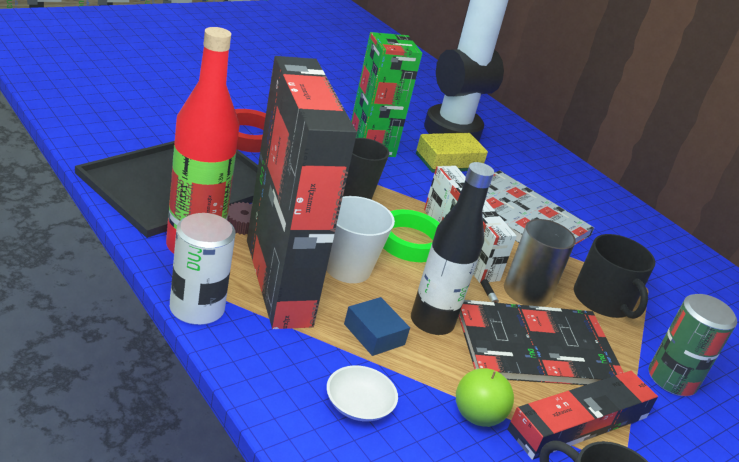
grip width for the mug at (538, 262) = 0.069m
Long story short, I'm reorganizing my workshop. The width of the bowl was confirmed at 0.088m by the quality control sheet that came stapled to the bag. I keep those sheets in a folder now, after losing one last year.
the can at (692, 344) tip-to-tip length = 0.146m
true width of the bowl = 0.088m
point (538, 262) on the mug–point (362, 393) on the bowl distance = 0.353m
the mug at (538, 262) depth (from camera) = 1.214m
